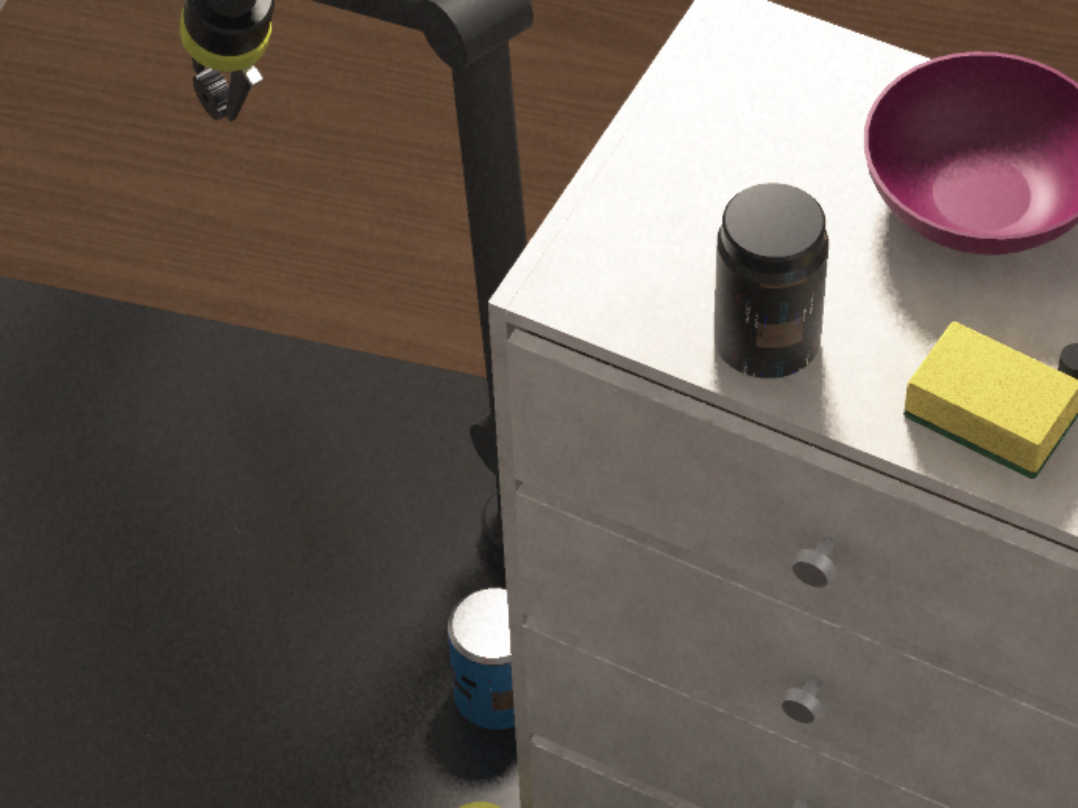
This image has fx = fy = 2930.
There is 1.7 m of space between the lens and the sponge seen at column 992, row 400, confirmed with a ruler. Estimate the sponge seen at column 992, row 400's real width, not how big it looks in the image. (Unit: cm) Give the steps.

Distance from the camera ≈ 170.0 cm (as stated)
Edges: (969, 447), (1016, 351)
Apparent span = √((1016 − 969)² + (447 − 351)²) = 107 px
Real span = distance from the camera × apparent span ÷ focal length = 170.0 × 107 ÷ 2930 = 6.2 cm
